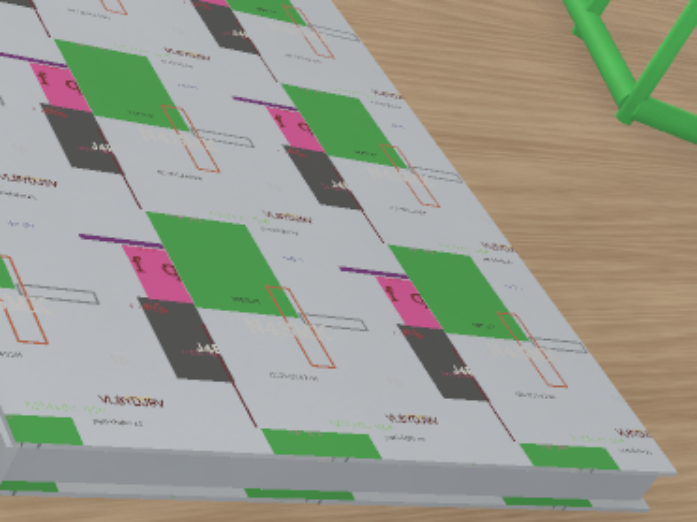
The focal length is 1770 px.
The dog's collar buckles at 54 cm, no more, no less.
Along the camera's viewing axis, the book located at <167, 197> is 32 cm out.
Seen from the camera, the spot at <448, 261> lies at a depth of 35 cm.
